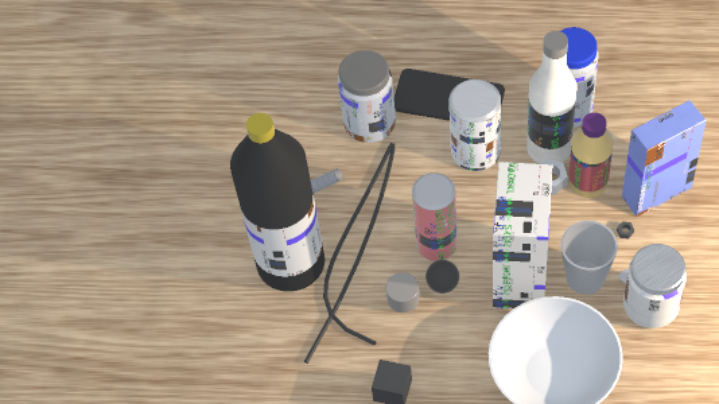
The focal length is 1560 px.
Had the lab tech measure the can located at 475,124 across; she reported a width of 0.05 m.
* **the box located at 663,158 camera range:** 1.52 m
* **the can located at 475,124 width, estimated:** 0.05 m
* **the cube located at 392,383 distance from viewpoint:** 1.48 m
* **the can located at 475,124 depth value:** 1.55 m
